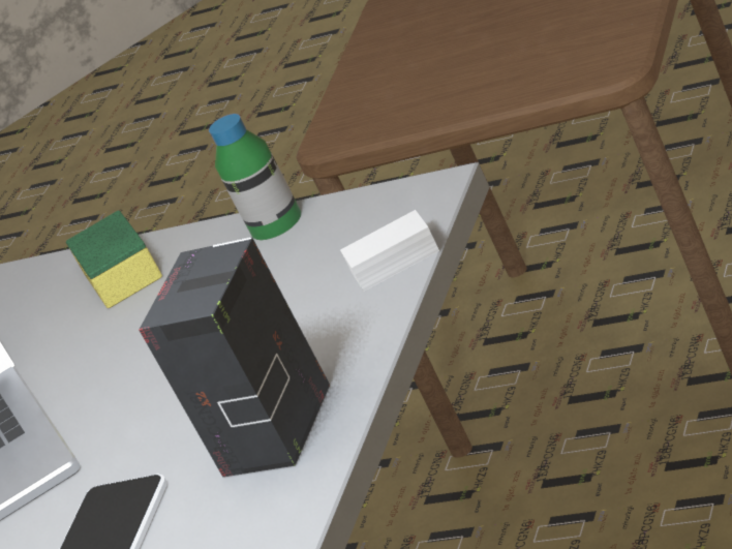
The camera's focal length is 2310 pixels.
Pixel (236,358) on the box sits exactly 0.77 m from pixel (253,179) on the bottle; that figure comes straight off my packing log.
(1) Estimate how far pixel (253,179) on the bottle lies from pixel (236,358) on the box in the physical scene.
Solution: Straight line: 0.77 m.
